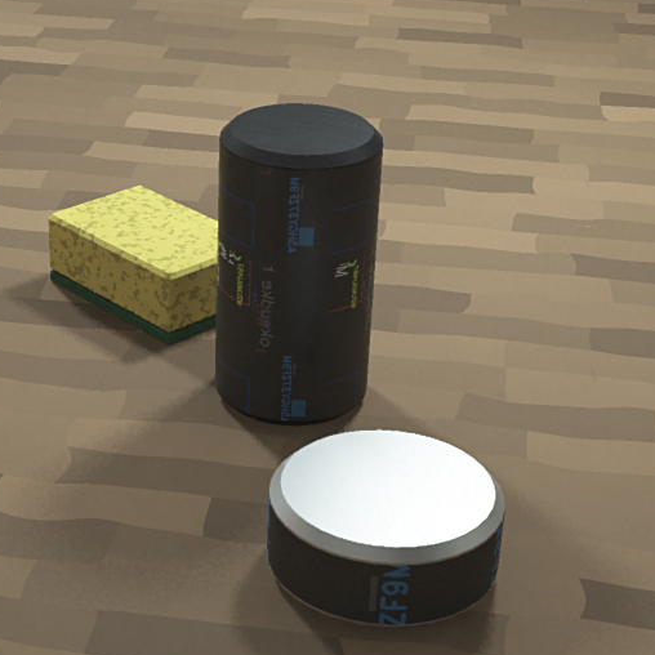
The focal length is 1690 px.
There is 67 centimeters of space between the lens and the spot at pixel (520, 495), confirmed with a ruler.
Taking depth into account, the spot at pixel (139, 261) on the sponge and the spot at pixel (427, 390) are 14.2 centimeters apart.
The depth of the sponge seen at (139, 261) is 76.3 centimeters.
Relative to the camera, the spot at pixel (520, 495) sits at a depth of 67 centimeters.
